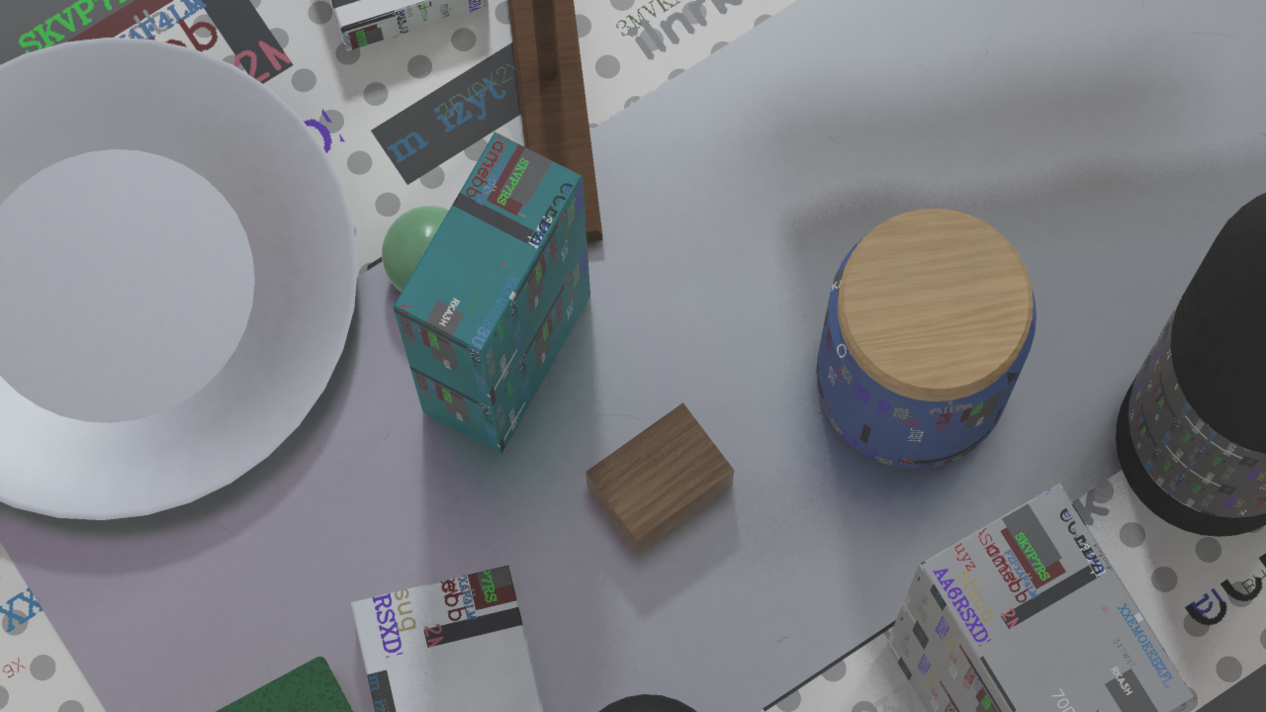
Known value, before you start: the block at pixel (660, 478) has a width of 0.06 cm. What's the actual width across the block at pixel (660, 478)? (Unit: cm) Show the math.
0.06 cm can't be right, so I'll go by the picture.
Depth ≈ 138.4 cm
Opposite edges: (608, 514), (711, 441)
Size in the image = sqrt((711 - 608)^2 + (514 - 441)^2) = 126 px
Focal length ≈ 3190 px
True size = depth * size in the image / focal length = 138.4 * 126 / 3190 = 5.5 cm
